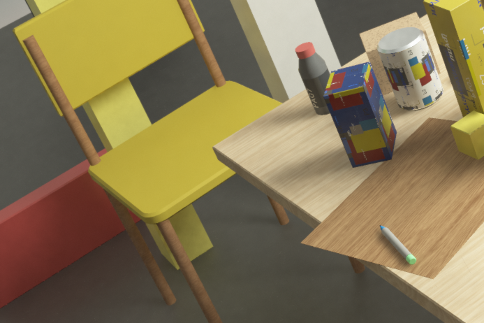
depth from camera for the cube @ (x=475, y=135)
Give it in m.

1.39 metres

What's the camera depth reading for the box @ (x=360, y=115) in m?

1.45 metres

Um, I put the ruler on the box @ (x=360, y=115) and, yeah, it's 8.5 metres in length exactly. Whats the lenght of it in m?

I think there's been a mix-up: it looks like 0.14 metres, not 8.5 metres.

